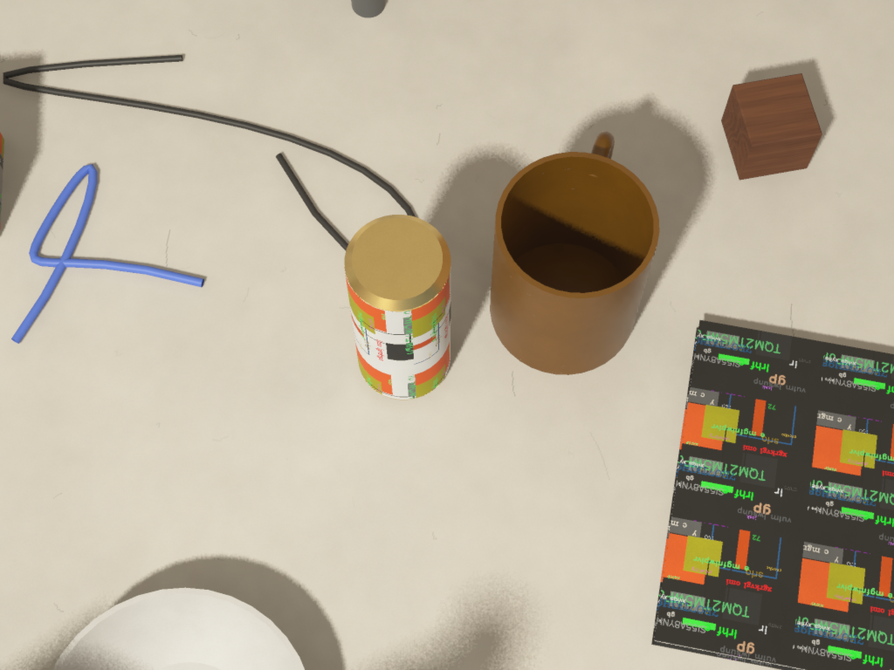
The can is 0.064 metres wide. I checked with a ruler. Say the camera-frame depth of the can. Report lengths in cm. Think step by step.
True span ≈ 6.4 cm (as stated)
Edges: (350, 307), (450, 307)
Span in pixels = 450 − 350 = 100 px
Focal length ≈ 1490 px
Depth = focal length × true span / span in pixels = 1490 × 6.4 / 100 = 95.4 cm
